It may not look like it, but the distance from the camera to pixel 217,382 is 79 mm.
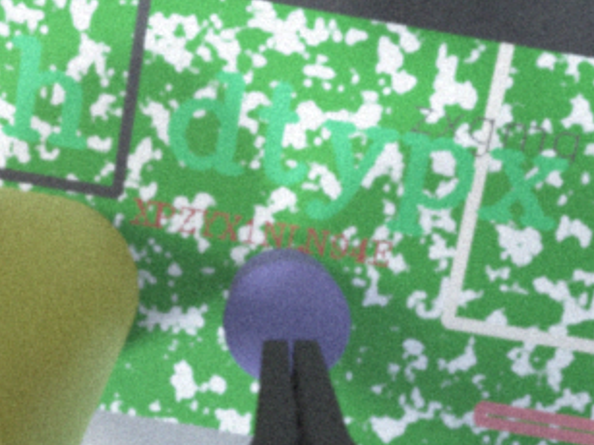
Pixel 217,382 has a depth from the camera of 79 mm.
